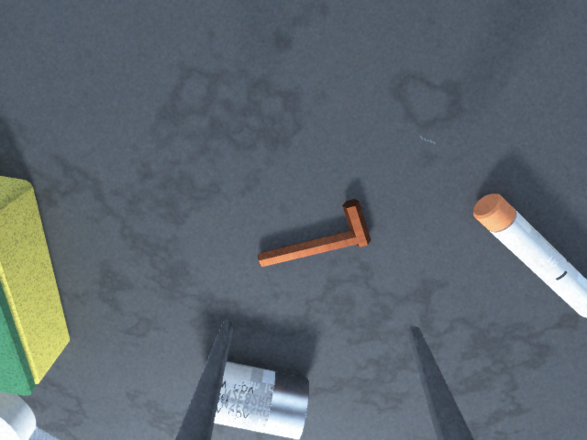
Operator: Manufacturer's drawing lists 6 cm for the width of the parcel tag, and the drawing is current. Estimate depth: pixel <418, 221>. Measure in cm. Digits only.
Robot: 17.9
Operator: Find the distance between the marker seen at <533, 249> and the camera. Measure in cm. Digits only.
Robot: 16.6
